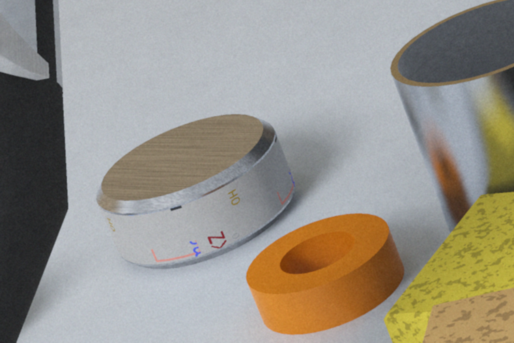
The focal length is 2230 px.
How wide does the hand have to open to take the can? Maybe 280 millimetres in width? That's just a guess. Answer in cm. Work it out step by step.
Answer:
Distance ≈ 98.1 cm
Edges: (109, 229), (283, 154)
Span in pixels = √((283 - 109)² + (229 - 154)²) = 189 px
Physical span = distance · span in pixels / focal length = 98.1 · 189 / 2230 = 8.3 cm
